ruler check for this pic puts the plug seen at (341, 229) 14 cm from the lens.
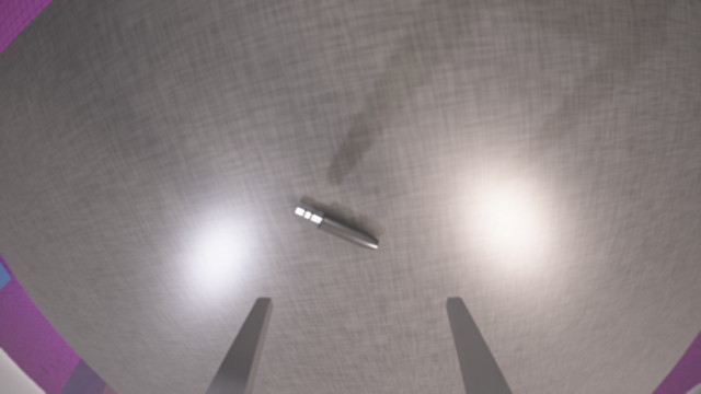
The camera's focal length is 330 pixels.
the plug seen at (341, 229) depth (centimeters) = 14
